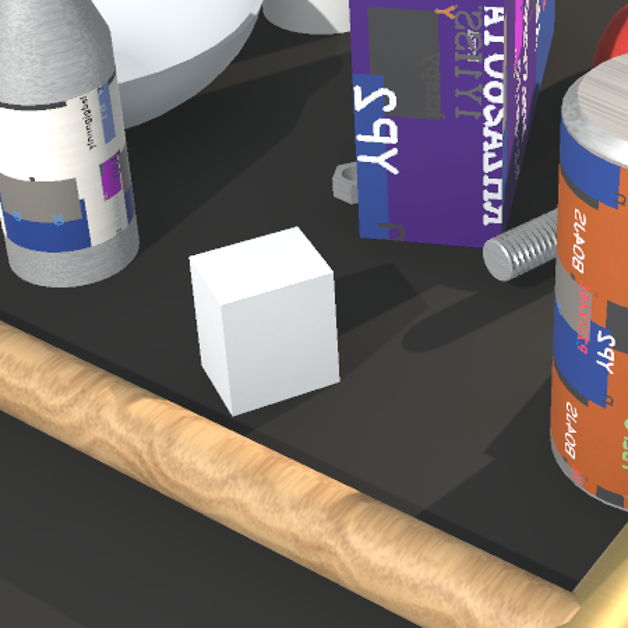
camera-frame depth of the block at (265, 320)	47 centimetres
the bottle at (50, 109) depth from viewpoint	51 centimetres
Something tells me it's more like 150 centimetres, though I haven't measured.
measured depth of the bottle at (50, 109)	51 centimetres
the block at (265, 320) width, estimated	5 centimetres
